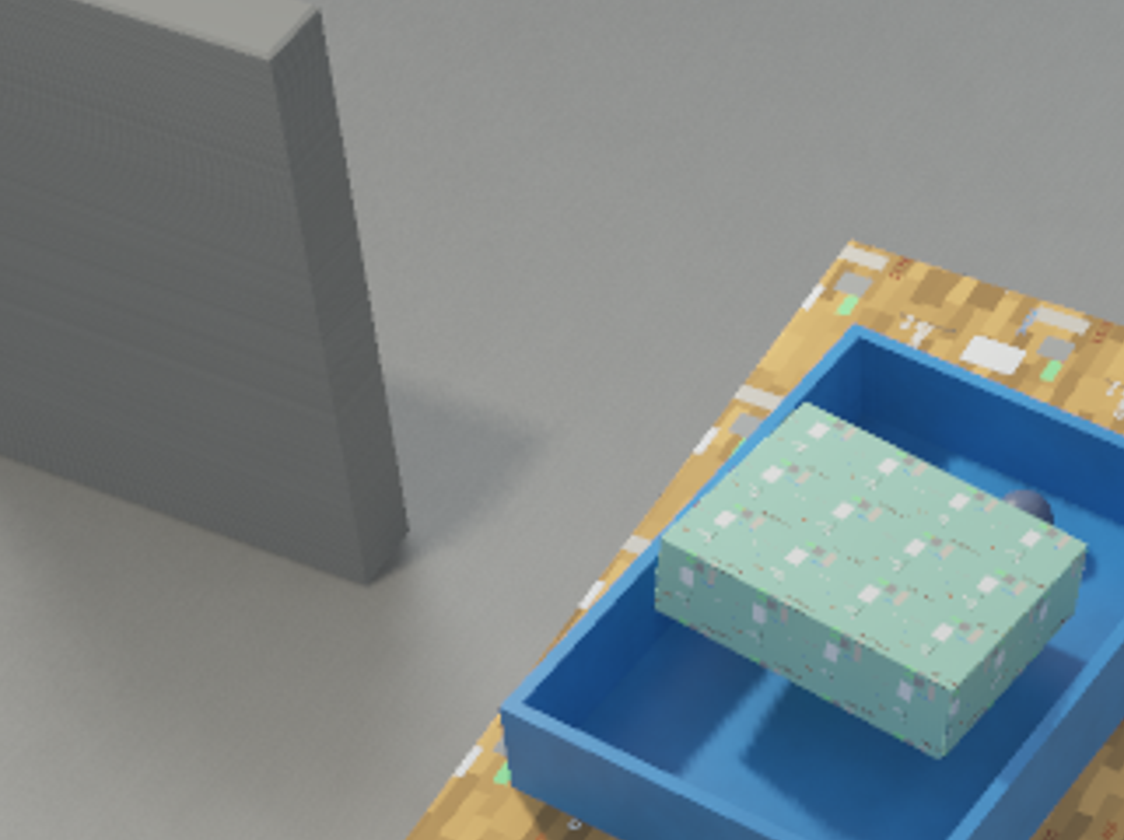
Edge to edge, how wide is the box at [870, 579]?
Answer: The width across the box at [870, 579] works out to 0.23m.
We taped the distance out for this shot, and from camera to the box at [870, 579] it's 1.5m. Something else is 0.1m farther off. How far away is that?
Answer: That would be 1.6m.
